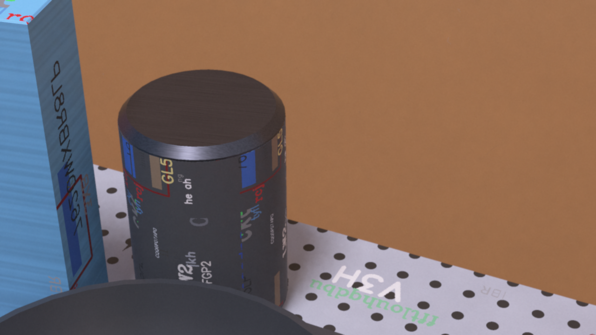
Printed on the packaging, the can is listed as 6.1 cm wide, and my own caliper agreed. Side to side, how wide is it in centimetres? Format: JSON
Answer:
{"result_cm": 6.1}
